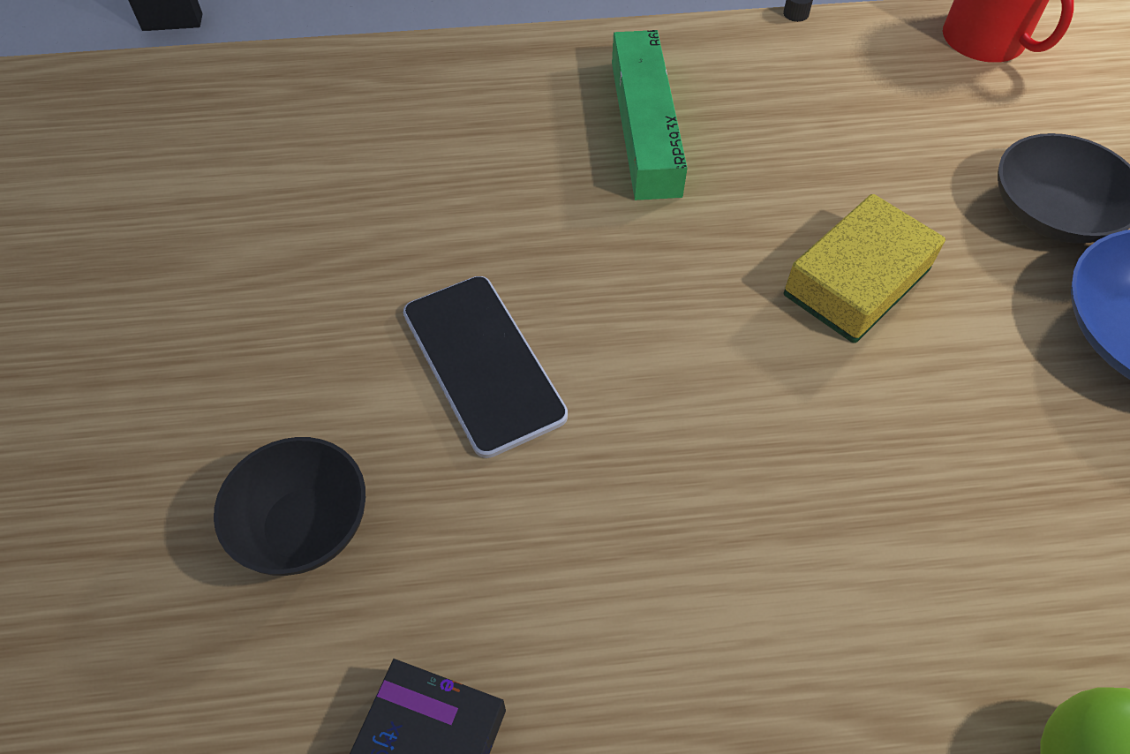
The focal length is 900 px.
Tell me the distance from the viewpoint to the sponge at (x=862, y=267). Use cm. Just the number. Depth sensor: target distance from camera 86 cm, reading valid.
86
